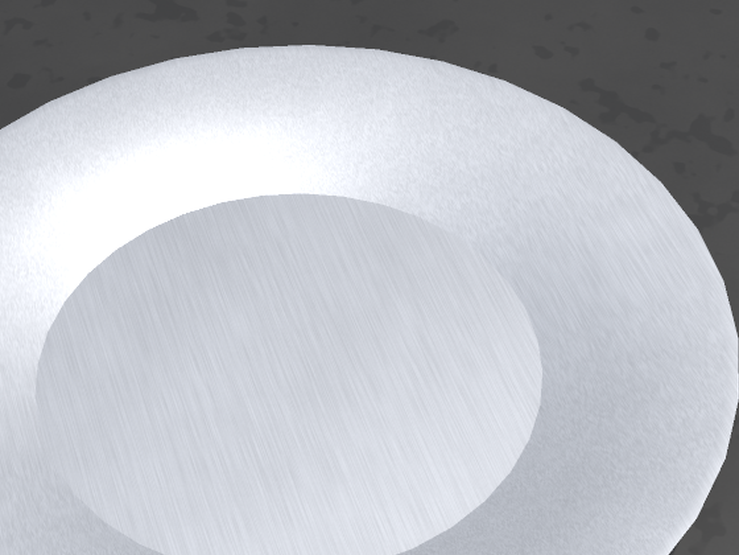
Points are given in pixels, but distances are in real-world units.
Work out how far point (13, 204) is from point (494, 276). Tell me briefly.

roughly 0.134 meters

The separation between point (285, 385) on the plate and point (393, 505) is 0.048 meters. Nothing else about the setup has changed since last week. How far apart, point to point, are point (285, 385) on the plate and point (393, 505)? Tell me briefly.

0.048 meters

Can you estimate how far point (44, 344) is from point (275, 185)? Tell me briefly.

Straight line: 0.084 meters.

